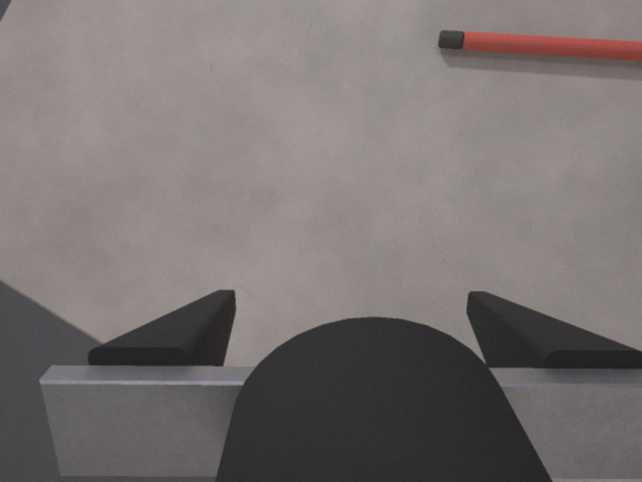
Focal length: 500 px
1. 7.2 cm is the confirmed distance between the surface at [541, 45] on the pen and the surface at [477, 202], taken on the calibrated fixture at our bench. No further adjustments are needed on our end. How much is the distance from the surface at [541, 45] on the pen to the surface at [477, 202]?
7.2 cm
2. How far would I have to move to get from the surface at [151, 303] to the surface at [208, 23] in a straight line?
I get 13.9 cm.
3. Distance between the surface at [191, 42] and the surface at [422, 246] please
Straight line: 15 cm.
